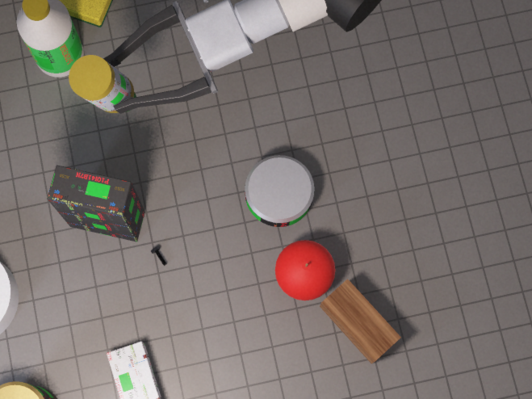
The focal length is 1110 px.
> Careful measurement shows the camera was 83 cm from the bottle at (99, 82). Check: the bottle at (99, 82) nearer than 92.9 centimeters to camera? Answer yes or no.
yes
